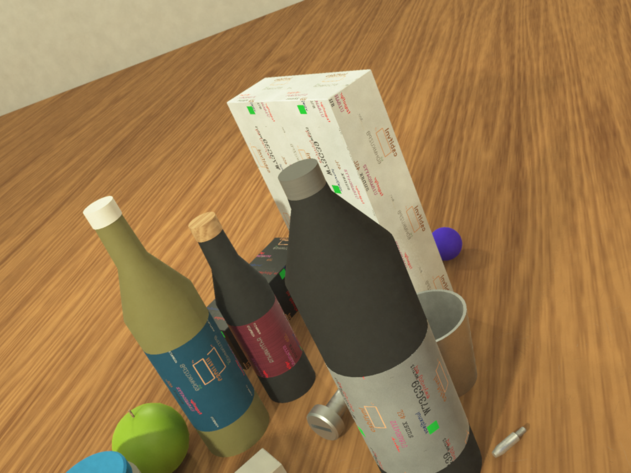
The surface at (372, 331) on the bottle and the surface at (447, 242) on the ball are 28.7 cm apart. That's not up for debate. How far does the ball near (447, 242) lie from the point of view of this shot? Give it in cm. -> 62.5 cm
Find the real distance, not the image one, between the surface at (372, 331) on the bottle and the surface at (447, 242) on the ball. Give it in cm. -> 28.7 cm
